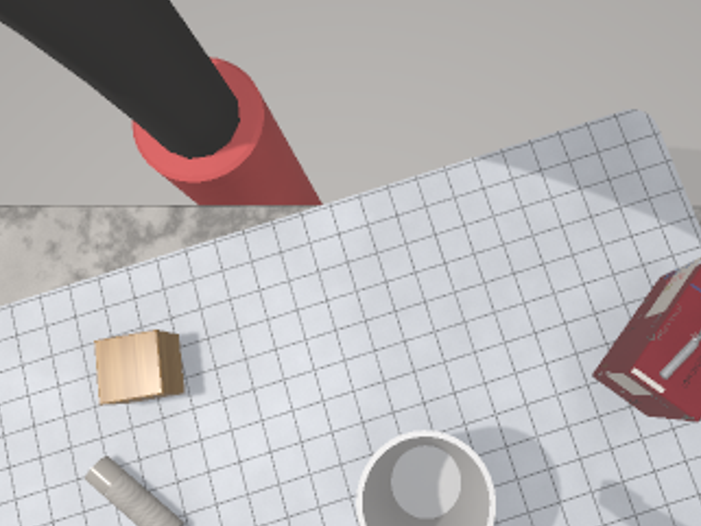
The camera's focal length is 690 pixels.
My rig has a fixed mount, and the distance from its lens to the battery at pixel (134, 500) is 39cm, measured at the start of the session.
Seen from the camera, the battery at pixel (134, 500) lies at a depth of 39cm.
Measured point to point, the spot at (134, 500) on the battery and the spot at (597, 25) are 109cm apart.
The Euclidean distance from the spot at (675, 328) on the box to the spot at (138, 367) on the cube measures 28cm.
